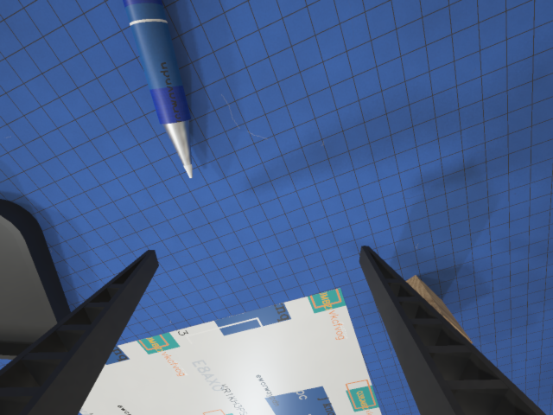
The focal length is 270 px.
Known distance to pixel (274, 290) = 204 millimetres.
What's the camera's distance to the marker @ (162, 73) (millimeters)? roughly 124 millimetres
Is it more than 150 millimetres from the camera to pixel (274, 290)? yep
